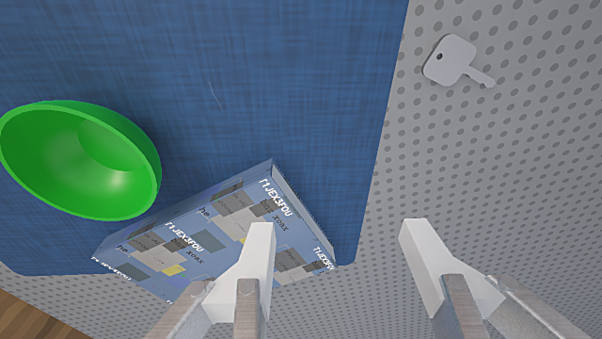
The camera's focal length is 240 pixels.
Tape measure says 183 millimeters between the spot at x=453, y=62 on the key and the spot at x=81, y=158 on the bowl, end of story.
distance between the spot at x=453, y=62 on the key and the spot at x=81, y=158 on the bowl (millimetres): 183
